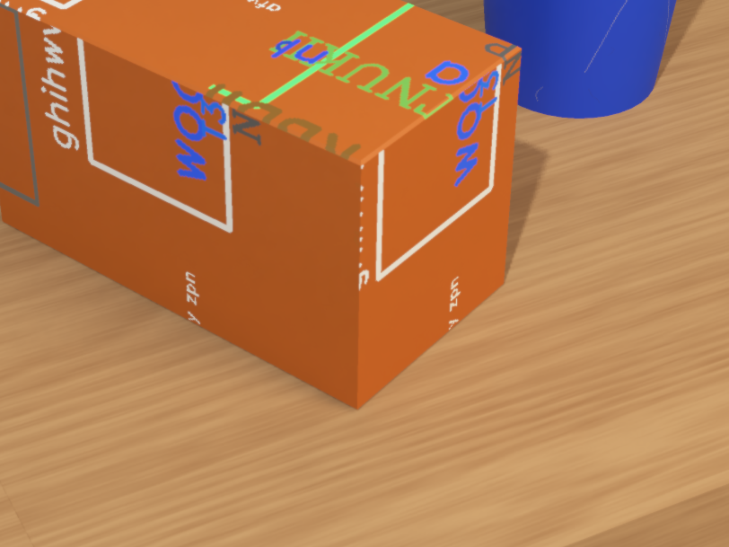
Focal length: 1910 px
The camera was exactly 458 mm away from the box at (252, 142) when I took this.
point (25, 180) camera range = 527 mm
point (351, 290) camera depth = 462 mm
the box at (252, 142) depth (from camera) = 458 mm
